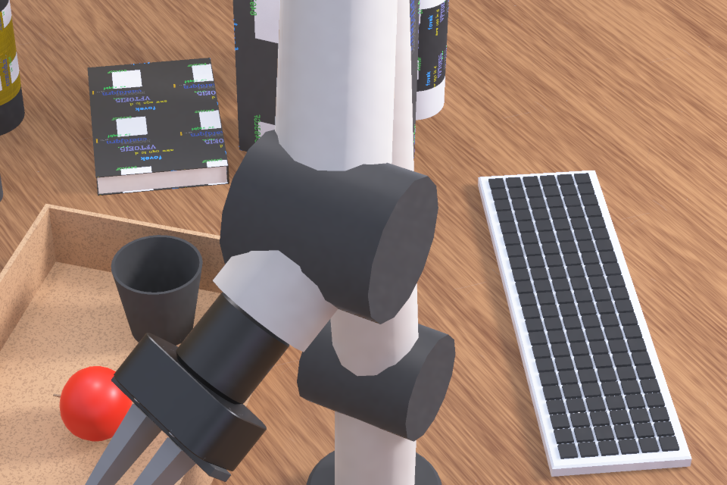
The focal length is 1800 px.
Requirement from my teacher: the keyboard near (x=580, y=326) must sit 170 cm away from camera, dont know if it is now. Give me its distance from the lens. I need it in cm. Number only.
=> 177.9
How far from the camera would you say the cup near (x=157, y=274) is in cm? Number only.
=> 179.3
